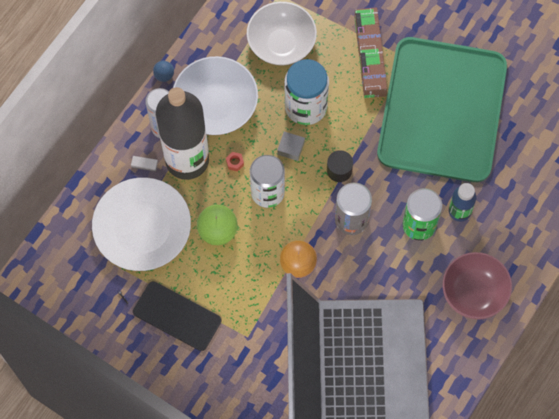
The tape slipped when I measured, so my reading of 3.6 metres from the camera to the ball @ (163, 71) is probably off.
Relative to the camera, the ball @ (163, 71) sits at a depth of 3 metres.
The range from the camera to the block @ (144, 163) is 2.9 metres.
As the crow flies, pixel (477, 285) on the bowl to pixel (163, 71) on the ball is 0.8 metres.
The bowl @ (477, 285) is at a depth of 2.9 metres.
